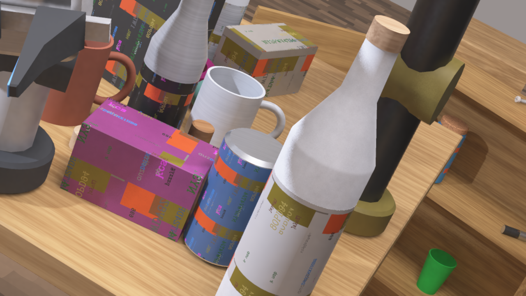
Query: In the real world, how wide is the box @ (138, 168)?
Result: 0.127 meters
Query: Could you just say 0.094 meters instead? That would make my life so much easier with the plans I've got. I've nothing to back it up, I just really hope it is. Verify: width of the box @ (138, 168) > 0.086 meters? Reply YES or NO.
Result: YES
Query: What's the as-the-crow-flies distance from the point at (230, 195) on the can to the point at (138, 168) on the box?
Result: 0.094 meters
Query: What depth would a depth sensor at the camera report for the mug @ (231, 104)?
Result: 1.111 meters
